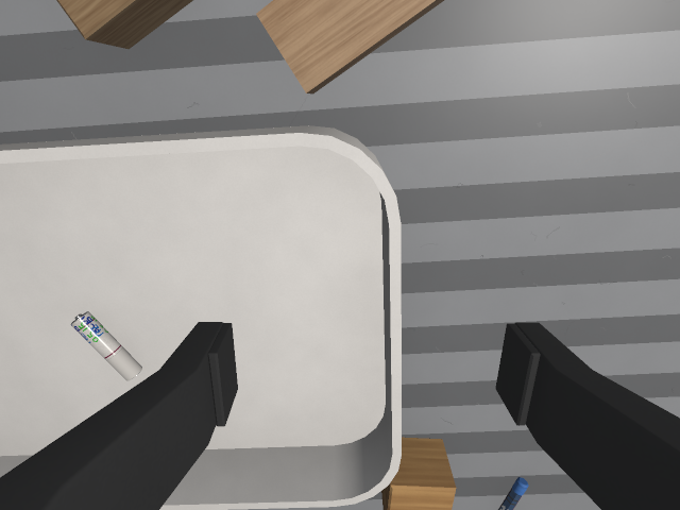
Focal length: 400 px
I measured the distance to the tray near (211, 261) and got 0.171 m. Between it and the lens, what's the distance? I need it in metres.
That's given as 0.171 m.

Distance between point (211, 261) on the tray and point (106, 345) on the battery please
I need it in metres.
Straight line: 0.062 m.

